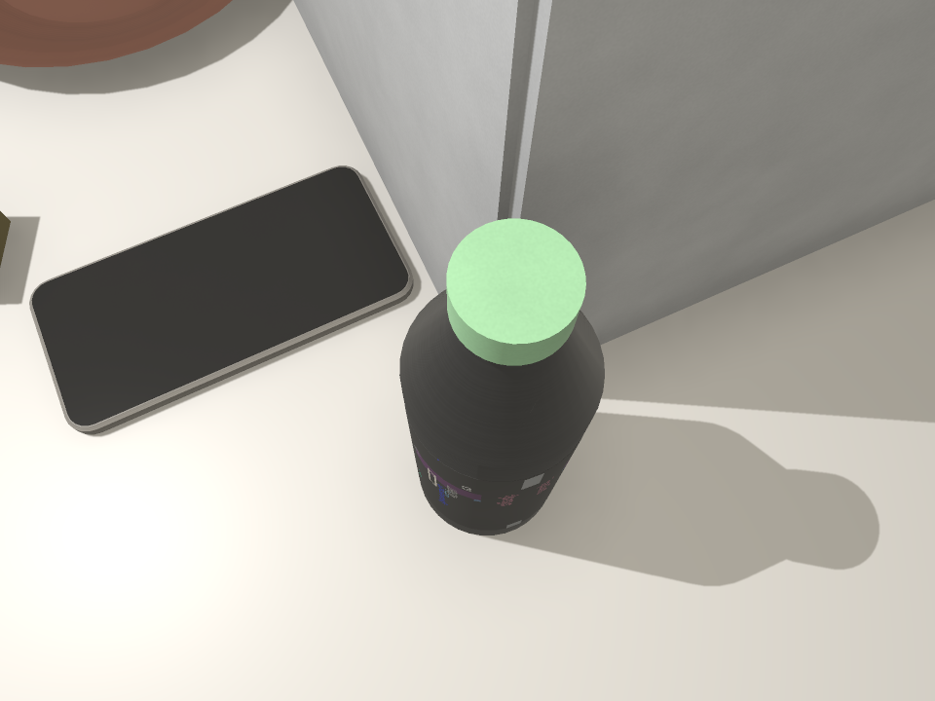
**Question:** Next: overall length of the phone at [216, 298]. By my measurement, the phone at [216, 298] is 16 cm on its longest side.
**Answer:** It's 16 cm long.

